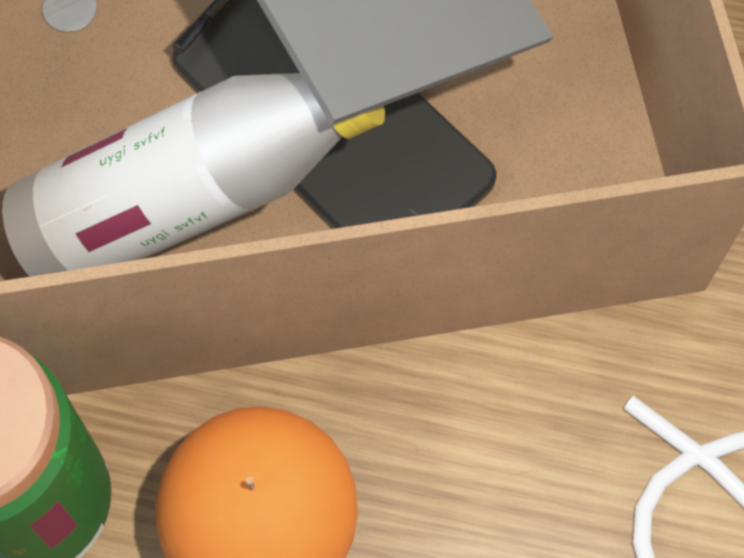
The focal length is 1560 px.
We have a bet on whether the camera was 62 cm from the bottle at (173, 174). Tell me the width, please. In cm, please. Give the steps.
Depth ~ 59.0 cm
Edges: (165, 109), (219, 224)
Size in pixels = sqrt((219 - 165)**2 + (224 - 109)**2) = 127 px
True size = depth * size in pixels / focal length = 59.0 * 127 / 1560 = 4.8 cm
